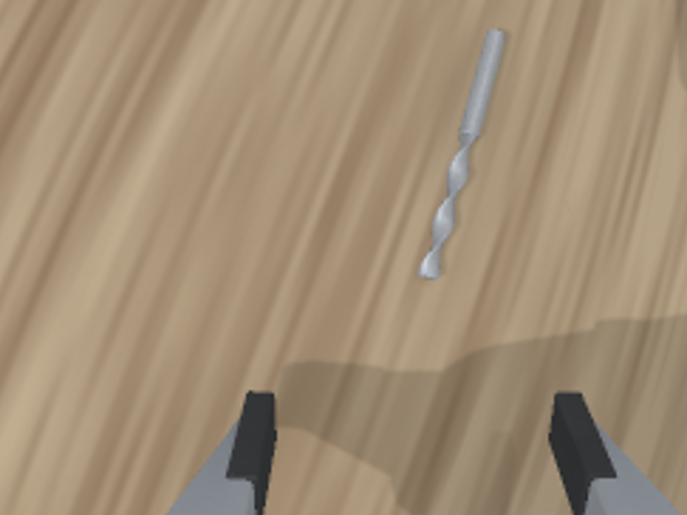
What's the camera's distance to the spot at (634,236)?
~18.3 cm
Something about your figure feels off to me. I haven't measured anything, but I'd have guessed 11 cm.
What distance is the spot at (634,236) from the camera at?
~18.3 cm
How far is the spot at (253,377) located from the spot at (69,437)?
~3.7 cm
